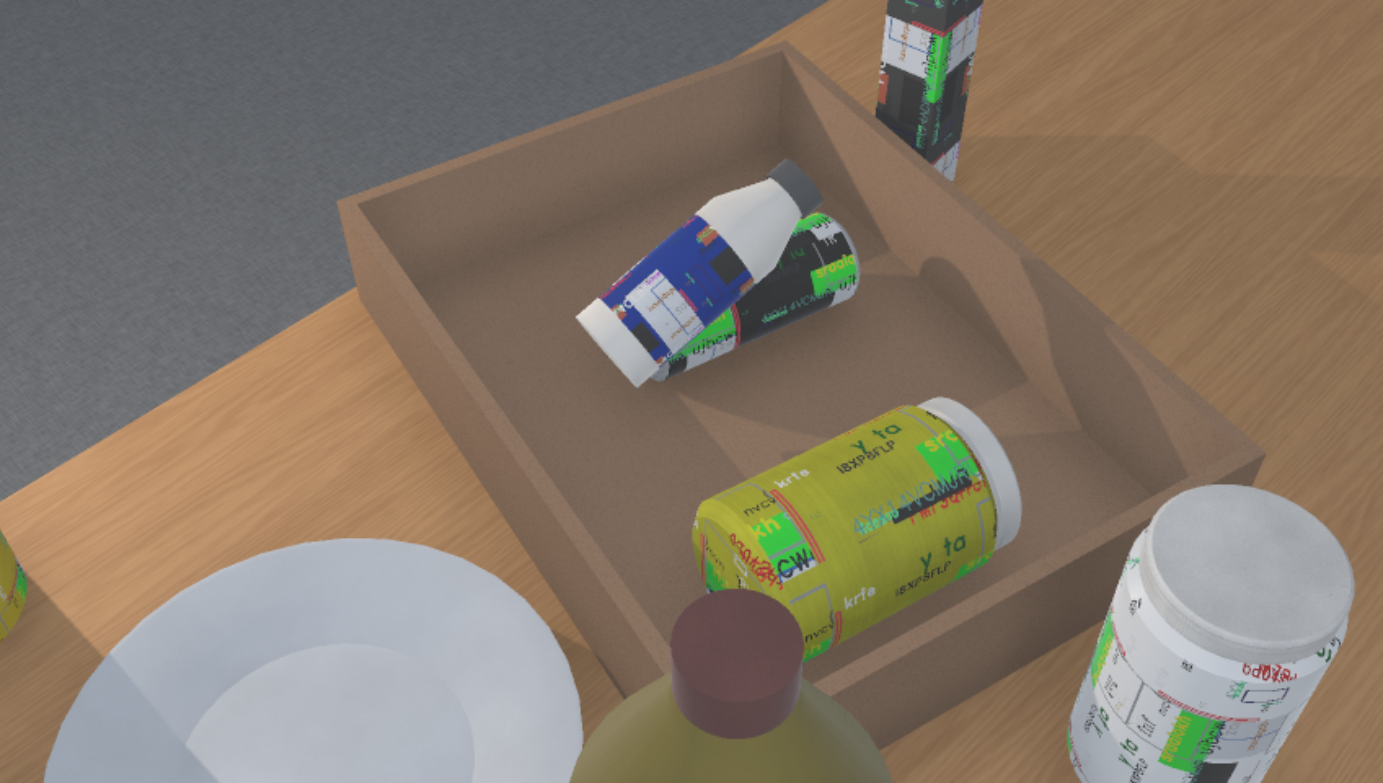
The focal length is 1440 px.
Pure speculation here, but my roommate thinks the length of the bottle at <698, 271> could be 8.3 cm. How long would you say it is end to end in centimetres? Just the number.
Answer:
13.7
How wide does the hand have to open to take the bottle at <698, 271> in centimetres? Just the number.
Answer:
4.6
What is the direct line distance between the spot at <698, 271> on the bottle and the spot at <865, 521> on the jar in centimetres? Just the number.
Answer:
16.2
